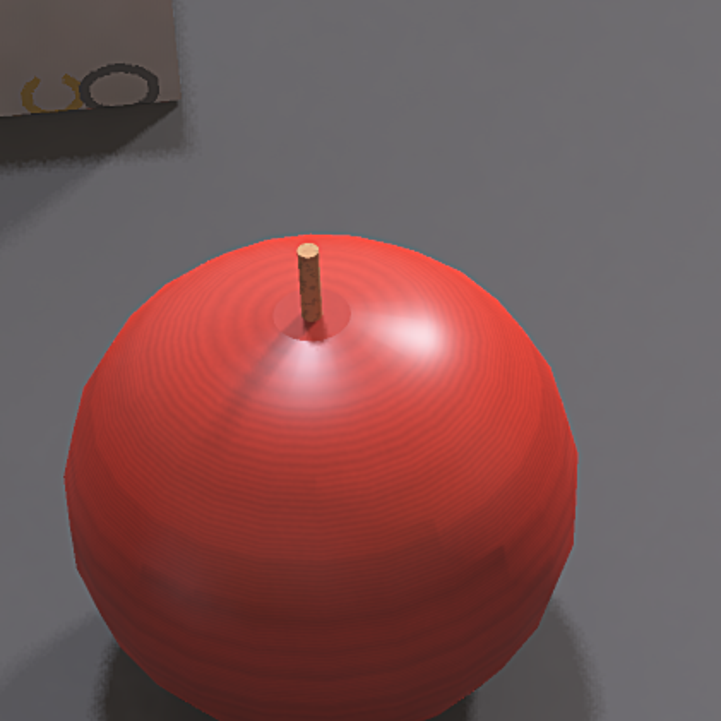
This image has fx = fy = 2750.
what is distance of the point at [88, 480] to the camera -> 331 millimeters
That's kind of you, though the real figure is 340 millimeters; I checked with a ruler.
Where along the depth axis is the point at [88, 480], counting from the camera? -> 340 millimeters
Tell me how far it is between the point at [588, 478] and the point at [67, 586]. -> 76 millimeters
